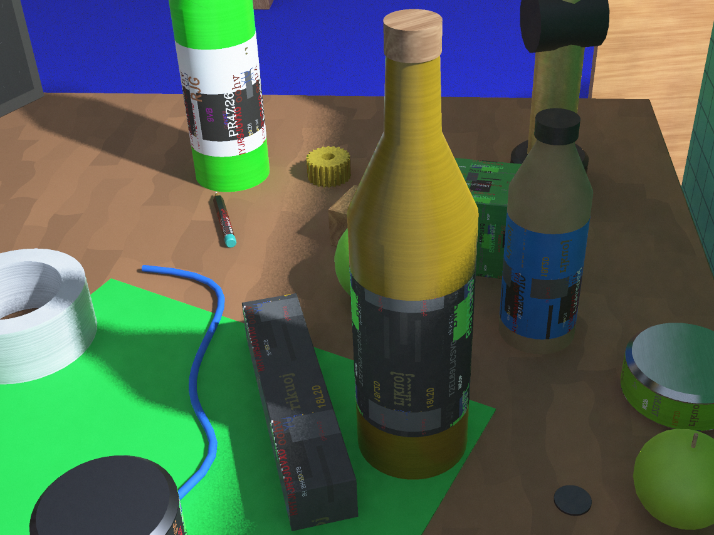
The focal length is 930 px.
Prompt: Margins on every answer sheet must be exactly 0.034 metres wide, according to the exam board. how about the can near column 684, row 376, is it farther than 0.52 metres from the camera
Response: Yes.

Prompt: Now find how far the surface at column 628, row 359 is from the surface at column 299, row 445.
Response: 0.24 metres.

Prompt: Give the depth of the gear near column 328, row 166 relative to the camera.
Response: 0.92 metres.

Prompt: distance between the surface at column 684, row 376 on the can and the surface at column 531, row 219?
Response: 0.15 metres.

